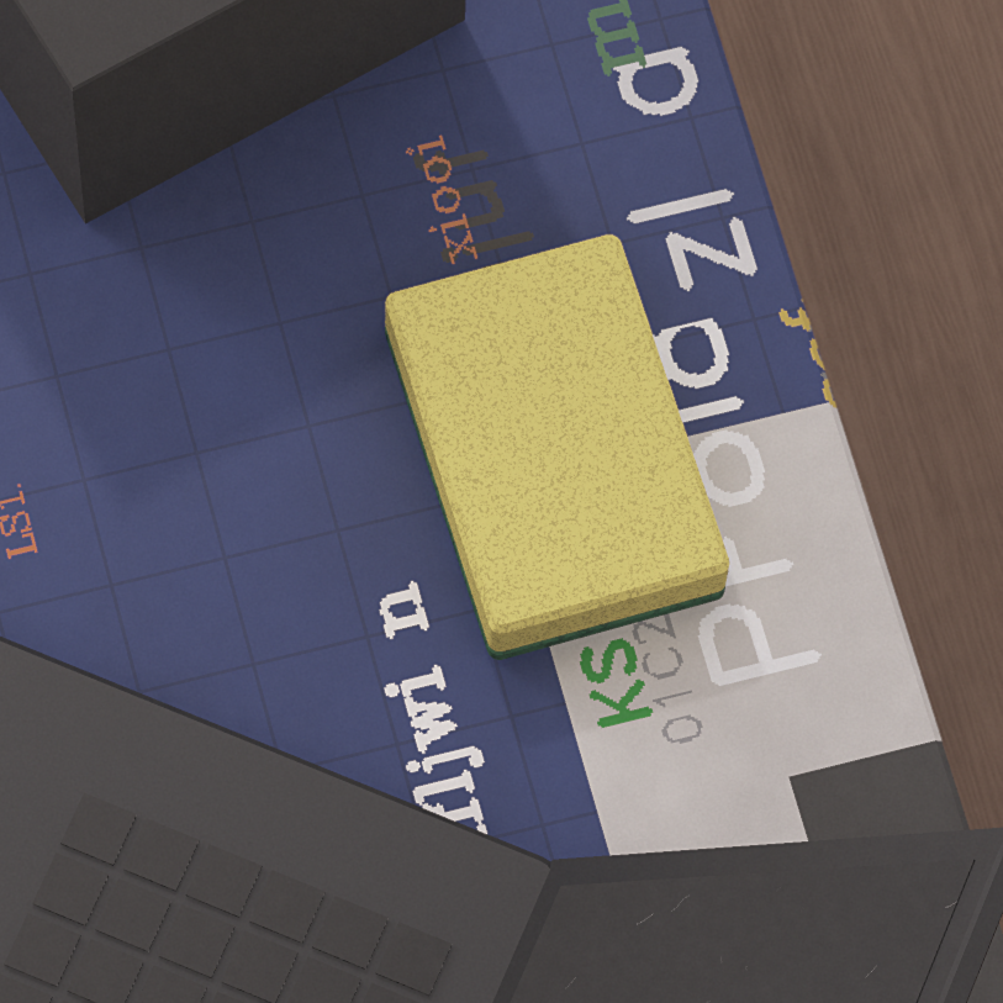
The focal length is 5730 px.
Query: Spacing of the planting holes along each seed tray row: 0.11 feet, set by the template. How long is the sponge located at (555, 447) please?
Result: 0.4 feet
